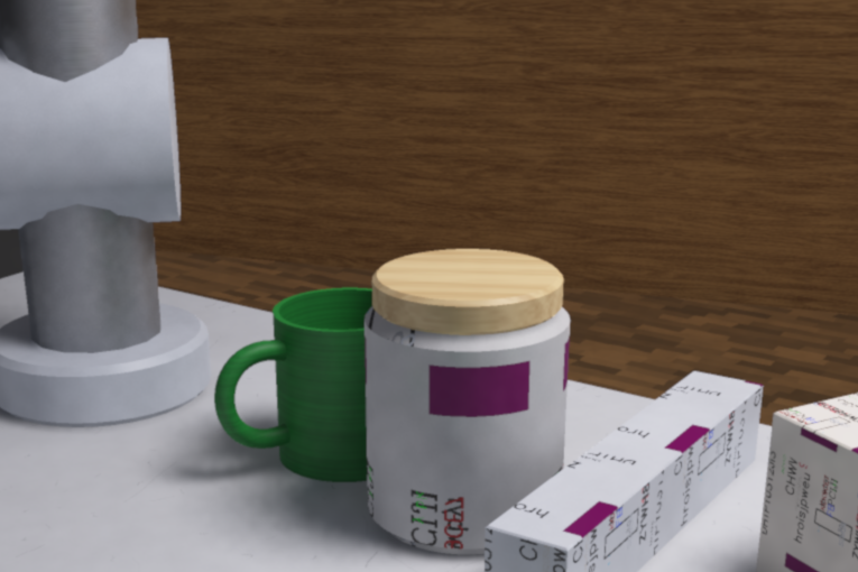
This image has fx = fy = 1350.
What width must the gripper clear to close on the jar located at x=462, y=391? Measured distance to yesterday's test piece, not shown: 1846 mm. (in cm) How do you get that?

Distance ~ 58.7 cm
Edge pixels: (366, 401), (565, 401)
Span in pixels = 565 - 366 = 199 px
Real span = distance * span in pixels / focal length = 58.7 * 199 / 1350 = 8.7 cm
